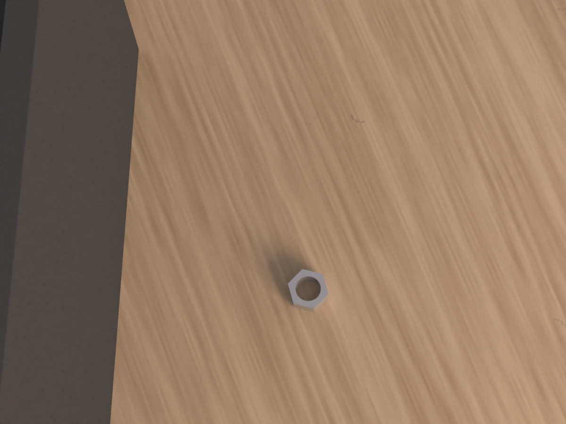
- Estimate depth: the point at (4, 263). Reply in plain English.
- 316 mm.
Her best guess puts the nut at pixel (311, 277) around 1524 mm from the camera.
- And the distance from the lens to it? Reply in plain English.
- 483 mm from the camera.
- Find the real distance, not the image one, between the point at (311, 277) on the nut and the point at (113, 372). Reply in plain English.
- My estimate is 77 mm.
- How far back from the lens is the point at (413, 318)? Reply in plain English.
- It's 484 mm away.
